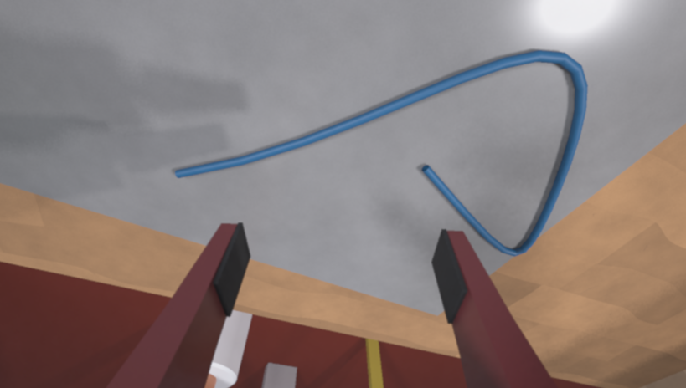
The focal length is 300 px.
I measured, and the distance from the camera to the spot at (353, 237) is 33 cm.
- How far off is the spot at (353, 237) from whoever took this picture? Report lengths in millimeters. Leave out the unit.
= 330
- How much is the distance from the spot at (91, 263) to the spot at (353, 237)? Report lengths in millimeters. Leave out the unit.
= 309
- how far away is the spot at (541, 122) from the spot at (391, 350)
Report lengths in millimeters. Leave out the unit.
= 2757
